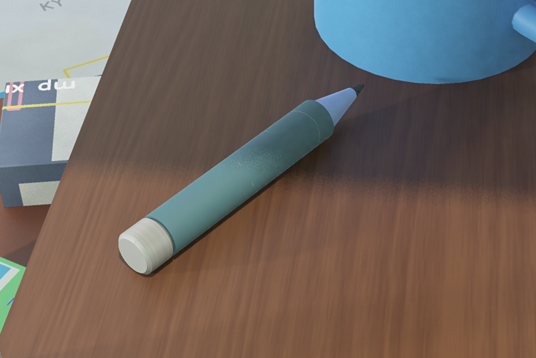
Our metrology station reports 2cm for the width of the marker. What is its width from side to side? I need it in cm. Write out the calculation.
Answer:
Physical size = 2.0 cm, as given
There's nothing to calculate: the width is 2.0 cm.
